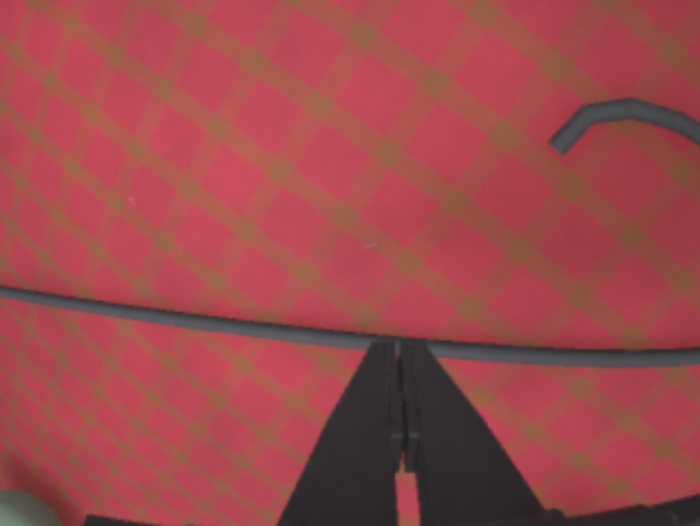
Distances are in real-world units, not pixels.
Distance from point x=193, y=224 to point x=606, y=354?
Approx. 132 millimetres.
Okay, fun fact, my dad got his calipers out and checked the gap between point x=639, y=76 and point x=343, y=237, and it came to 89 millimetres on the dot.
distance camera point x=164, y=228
Approx. 158 millimetres.
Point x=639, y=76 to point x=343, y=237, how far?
89 millimetres.
